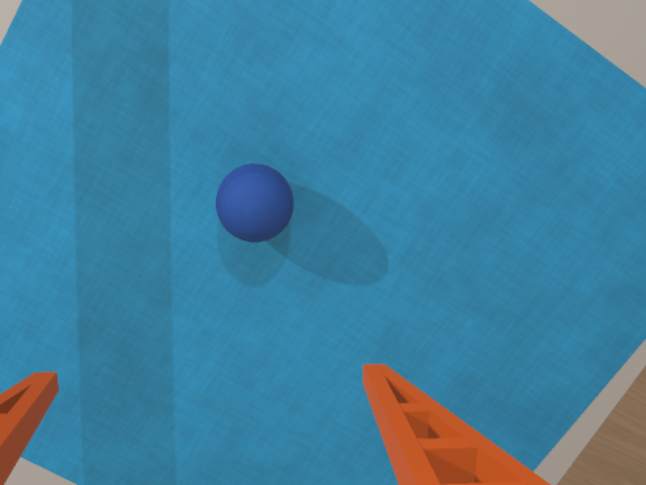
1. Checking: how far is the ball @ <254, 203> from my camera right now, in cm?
33.4
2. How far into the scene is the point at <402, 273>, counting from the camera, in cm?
39.7
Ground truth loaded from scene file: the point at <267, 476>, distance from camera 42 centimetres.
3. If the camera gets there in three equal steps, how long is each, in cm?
14
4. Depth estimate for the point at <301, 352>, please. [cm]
40.1
